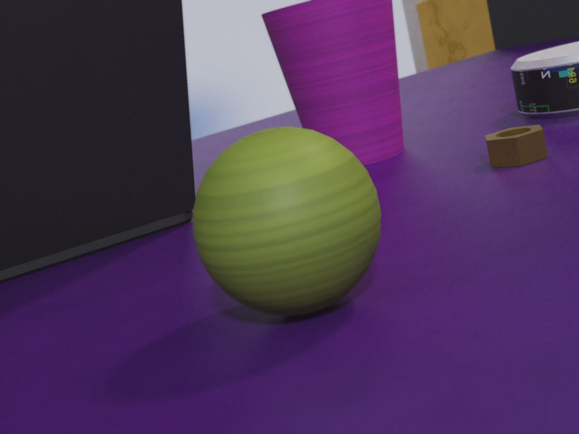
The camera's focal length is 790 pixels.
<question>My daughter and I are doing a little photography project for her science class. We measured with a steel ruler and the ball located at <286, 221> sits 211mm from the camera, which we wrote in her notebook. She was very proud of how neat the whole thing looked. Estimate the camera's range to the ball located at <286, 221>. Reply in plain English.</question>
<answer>The distance between the lens and the ball located at <286, 221> is 211mm.</answer>
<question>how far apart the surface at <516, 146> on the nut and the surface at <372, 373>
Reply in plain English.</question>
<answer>Between the surface at <516, 146> on the nut and the surface at <372, 373>, the distance is 204mm.</answer>
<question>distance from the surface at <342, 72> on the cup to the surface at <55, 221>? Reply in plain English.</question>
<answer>In the real scene, the surface at <342, 72> on the cup and the surface at <55, 221> are separated by 176mm, point to point.</answer>
